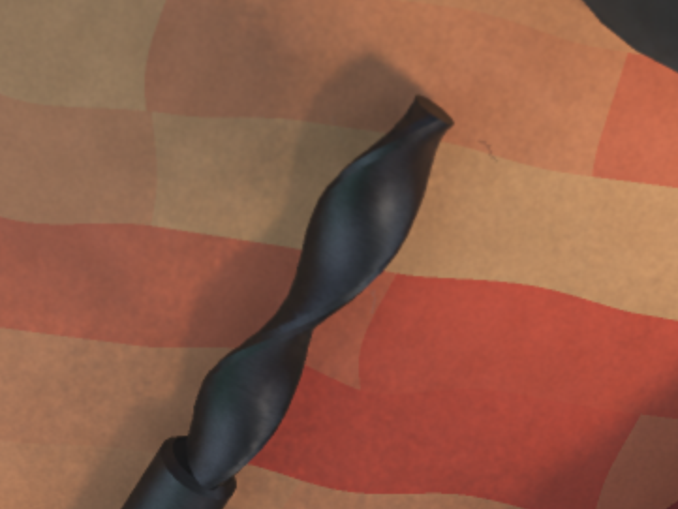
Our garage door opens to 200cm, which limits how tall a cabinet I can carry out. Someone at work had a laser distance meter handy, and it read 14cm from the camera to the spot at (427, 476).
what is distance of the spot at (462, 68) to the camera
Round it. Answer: 12cm.
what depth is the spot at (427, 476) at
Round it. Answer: 14cm.
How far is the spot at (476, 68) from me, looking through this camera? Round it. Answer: 12cm.
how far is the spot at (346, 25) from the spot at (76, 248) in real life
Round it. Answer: 4cm.
